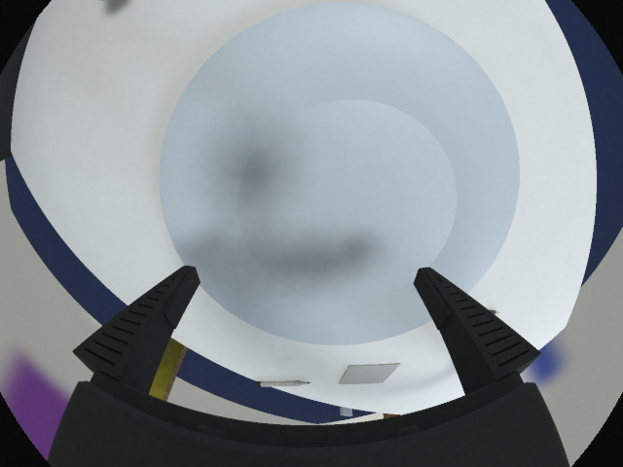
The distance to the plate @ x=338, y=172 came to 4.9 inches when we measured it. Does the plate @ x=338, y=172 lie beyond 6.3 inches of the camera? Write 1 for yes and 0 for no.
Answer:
0
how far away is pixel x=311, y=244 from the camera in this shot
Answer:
5.9 inches.
